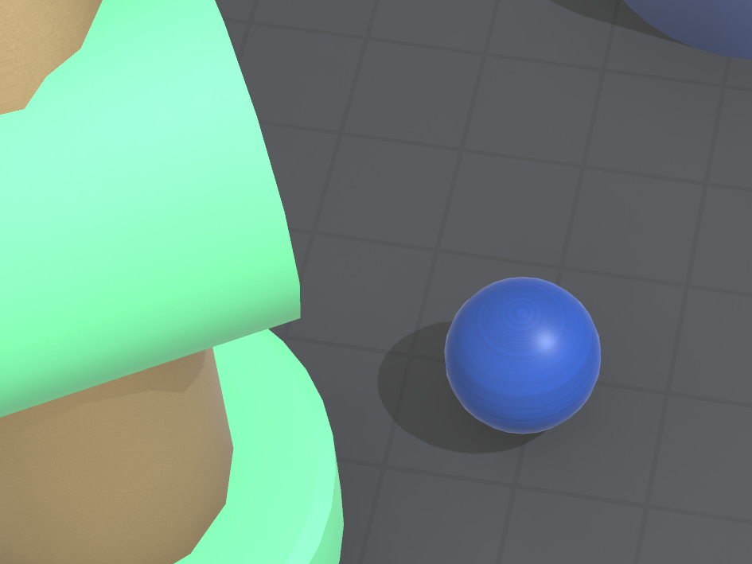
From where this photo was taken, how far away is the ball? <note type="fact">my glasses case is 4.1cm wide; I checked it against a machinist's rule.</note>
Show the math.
Actual span ≈ 3.9 cm
Edges: (453, 320), (592, 390)
Span in pixels = √((592 − 453)² + (390 − 320)²) = 156 px
Focal length ≈ 2840 px
Distance from the camera = focal length × actual span / span in pixels = 2840 × 3.9 / 156 = 71.0 cm
